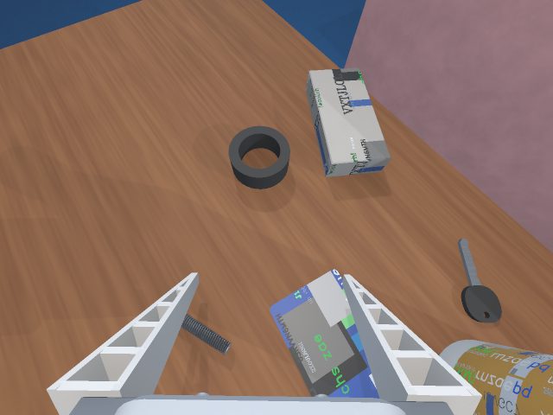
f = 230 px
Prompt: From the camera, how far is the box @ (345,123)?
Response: 0.185 metres

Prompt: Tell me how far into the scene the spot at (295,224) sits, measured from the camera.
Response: 0.175 metres

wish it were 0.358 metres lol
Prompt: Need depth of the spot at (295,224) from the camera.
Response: 0.175 metres

